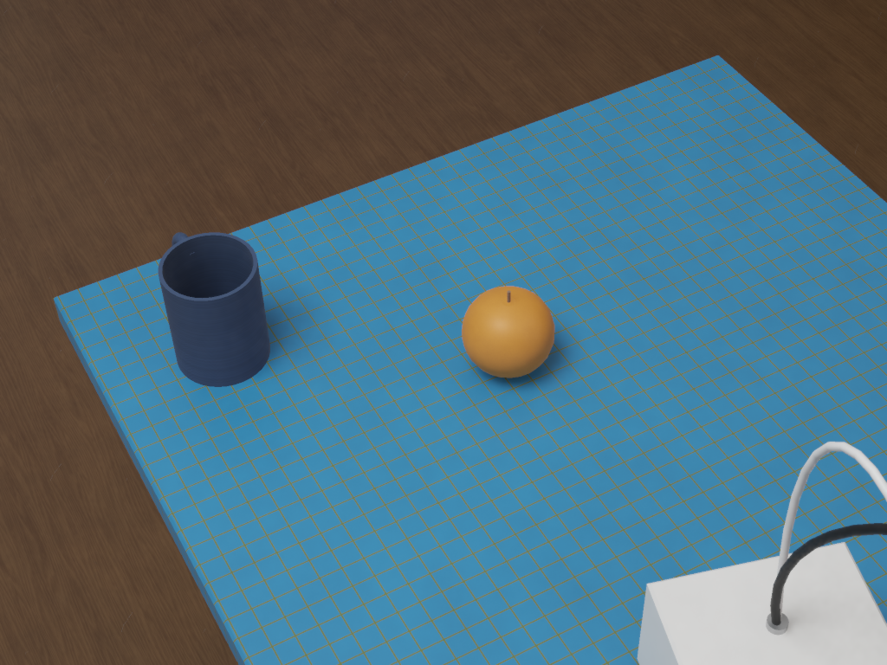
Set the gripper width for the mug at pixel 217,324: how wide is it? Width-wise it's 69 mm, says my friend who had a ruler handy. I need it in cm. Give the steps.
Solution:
Actual size: about 6.9 cm, as given
There's nothing to calculate: the width is 6.9 cm.
